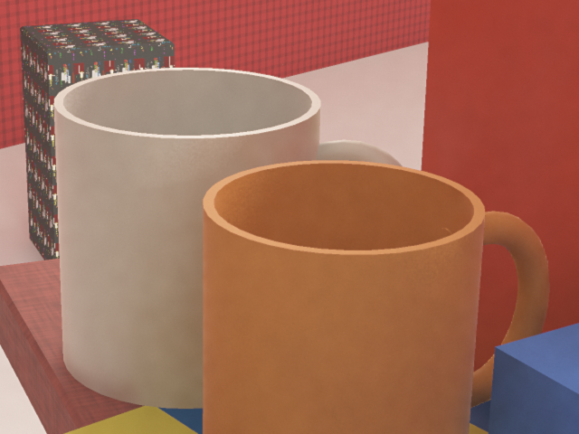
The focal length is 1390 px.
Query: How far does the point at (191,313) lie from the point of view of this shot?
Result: about 45.2 centimetres
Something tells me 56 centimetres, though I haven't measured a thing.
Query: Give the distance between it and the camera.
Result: about 45.2 centimetres
